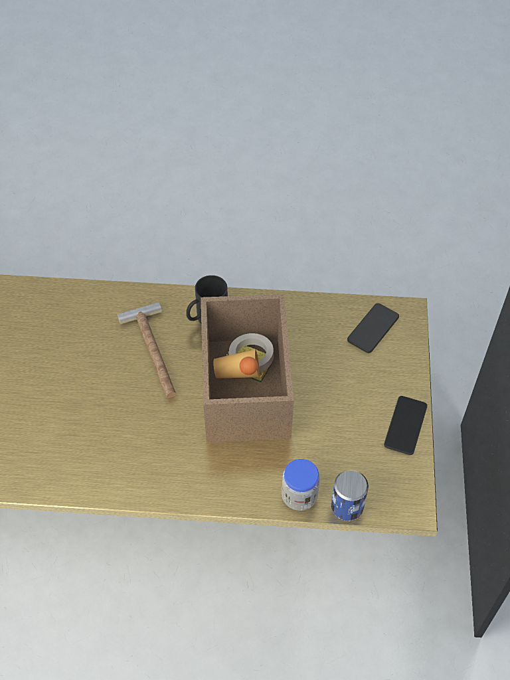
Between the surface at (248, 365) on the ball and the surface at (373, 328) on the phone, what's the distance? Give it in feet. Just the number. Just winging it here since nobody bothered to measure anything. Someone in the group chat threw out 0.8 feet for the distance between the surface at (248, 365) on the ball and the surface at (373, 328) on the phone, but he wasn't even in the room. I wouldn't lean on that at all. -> 1.3
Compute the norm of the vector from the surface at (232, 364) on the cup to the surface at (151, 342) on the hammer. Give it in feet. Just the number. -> 0.8
